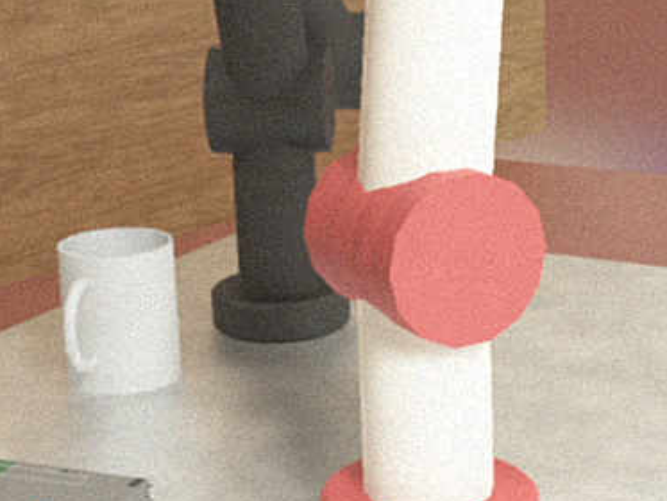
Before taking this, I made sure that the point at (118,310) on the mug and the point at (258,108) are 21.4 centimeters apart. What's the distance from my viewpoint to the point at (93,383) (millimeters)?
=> ~1391 millimetres.
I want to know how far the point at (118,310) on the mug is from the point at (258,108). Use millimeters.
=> 214 millimetres.
